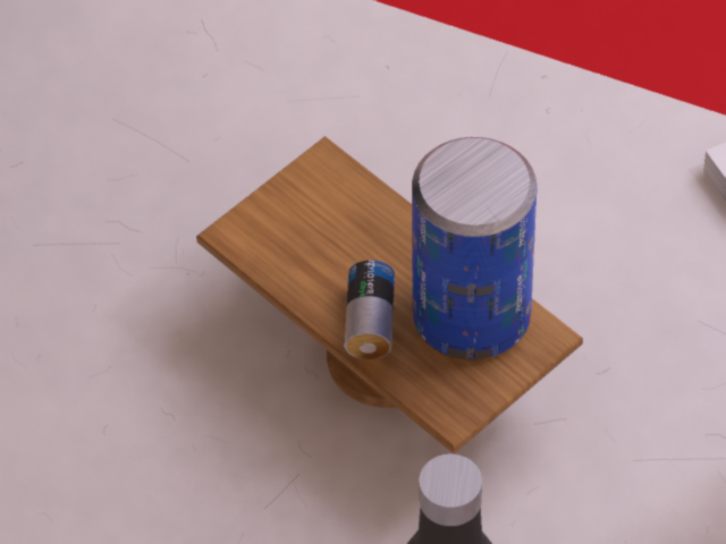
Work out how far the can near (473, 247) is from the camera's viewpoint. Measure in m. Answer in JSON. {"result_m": 1.63}
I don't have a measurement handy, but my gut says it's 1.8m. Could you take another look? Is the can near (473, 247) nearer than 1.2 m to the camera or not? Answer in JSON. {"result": false}
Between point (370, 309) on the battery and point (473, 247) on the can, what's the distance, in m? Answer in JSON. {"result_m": 0.1}
